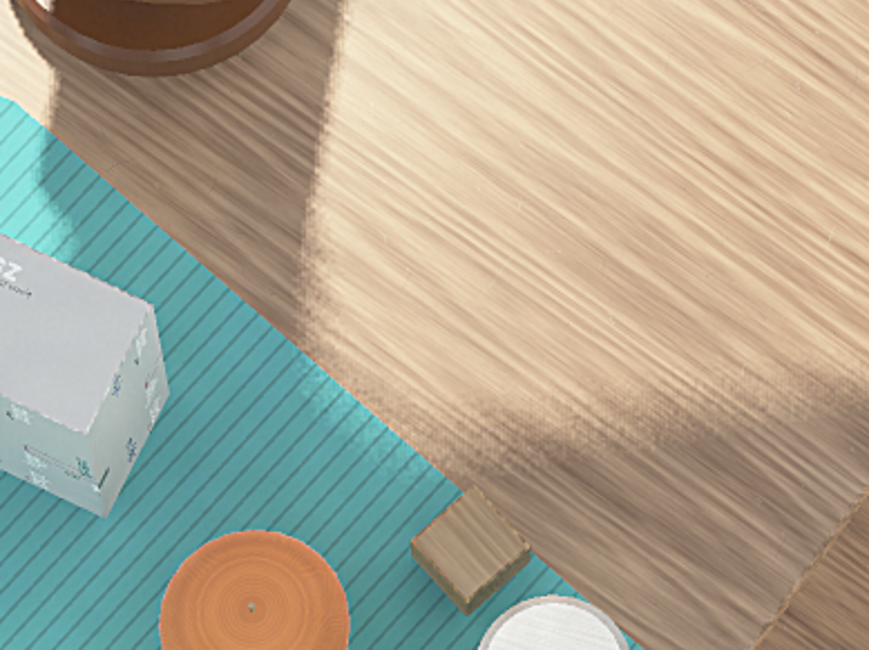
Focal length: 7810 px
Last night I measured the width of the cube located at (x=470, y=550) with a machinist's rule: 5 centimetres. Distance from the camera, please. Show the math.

Real size ≈ 5.0 cm (your figure)
Endpoints: (437, 580), (503, 521)
Size in the image = √((503 − 437)² + (580 − 521)²) = 89 px
Depth = focal length × real size / size in the image = 7810 × 5.0 / 89 = 438.8 cm
